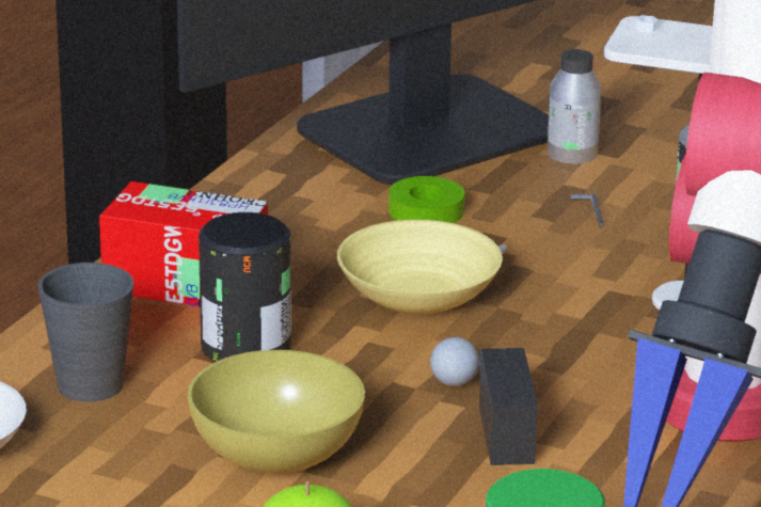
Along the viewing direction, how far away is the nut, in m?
2.26
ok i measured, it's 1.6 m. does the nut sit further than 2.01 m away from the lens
No.
